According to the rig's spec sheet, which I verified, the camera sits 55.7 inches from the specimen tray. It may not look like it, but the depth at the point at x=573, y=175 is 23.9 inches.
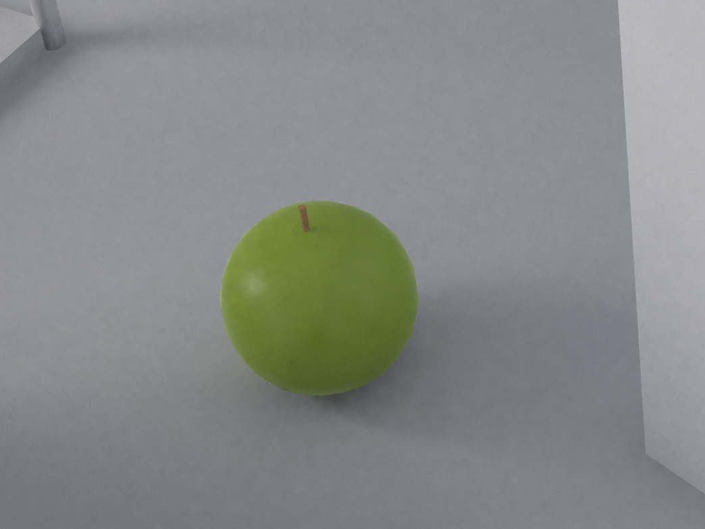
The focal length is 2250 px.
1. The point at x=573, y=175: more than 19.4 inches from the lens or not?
Yes
